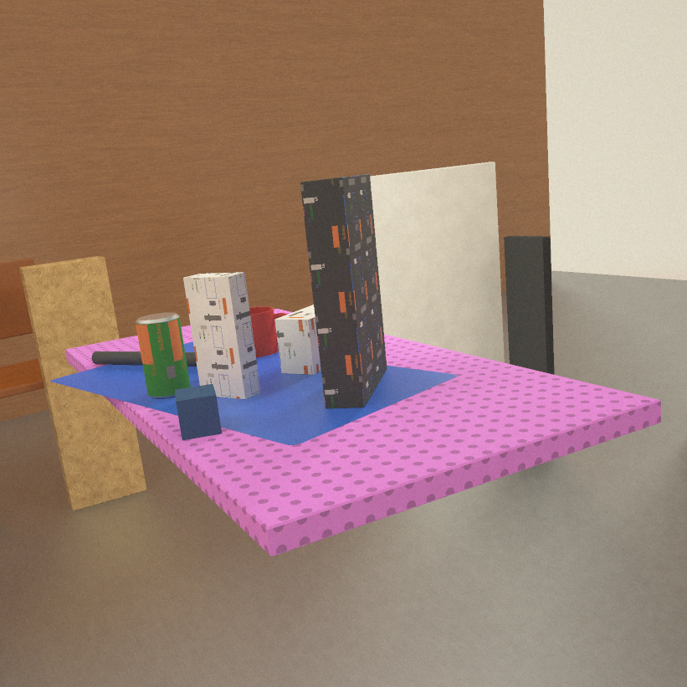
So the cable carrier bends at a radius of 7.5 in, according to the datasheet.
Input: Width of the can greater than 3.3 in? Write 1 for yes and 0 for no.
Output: 0
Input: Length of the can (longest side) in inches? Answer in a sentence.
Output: The longest visible dimension of the can is 5 in.
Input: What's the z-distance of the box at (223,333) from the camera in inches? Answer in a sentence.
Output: The range from the camera to the box at (223,333) is 41.9 in.
